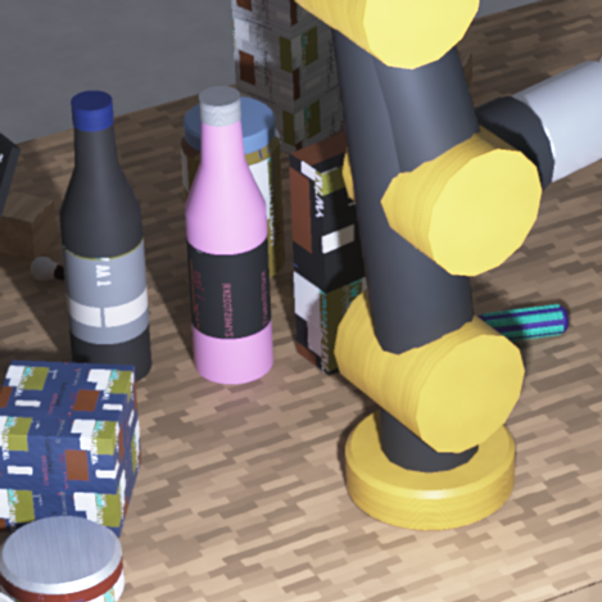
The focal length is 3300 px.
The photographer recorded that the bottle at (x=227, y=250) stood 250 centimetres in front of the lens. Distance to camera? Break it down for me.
Depth ≈ 250.0 cm (from the question)
Answer: 250.0 cm
